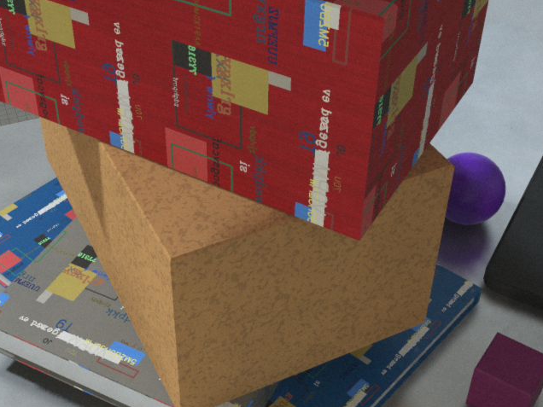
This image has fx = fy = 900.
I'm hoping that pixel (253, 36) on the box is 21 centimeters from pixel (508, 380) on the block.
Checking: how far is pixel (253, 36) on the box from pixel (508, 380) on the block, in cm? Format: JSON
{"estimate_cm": 19.9}
